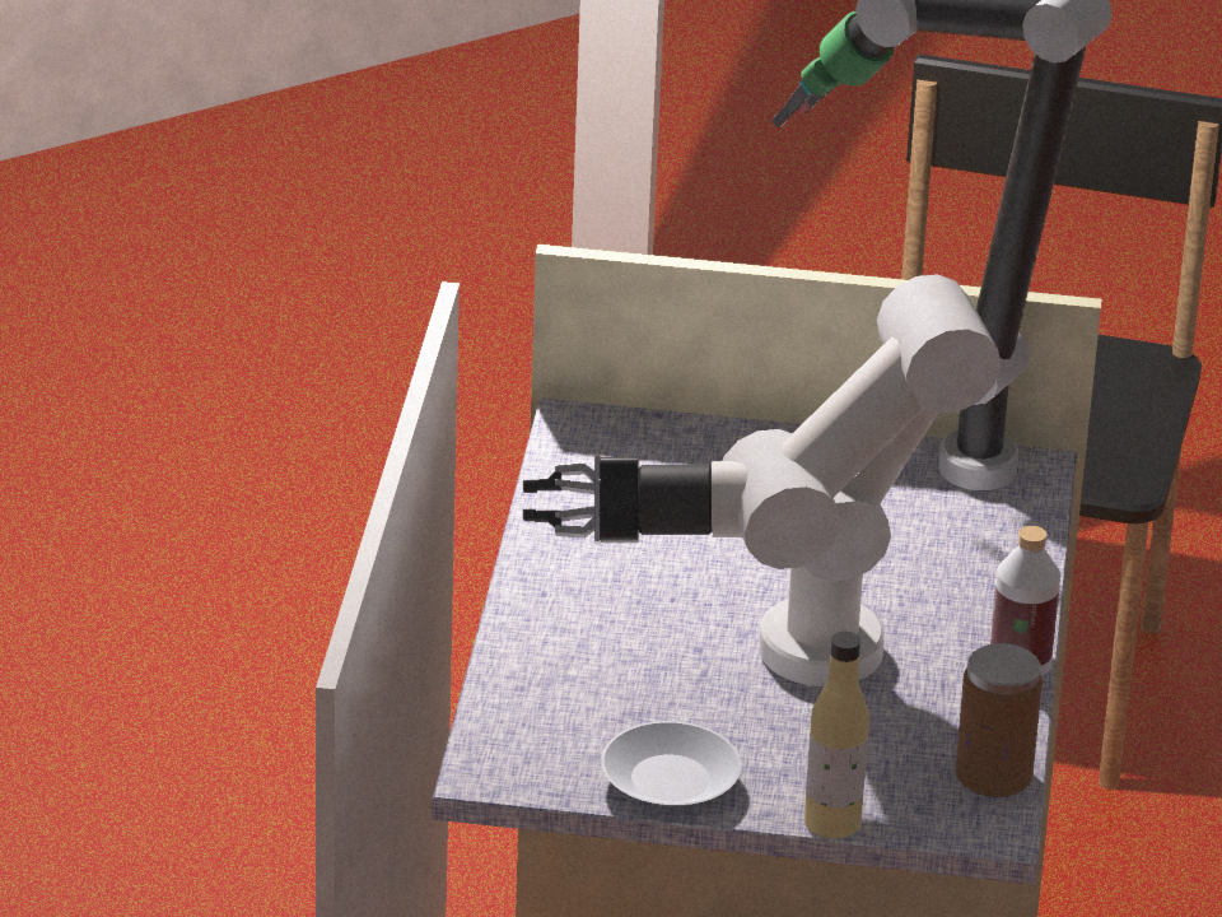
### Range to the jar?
5.13 m

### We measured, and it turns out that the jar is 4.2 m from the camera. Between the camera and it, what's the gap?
4.2 m

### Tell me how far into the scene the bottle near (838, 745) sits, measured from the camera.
4.14 m

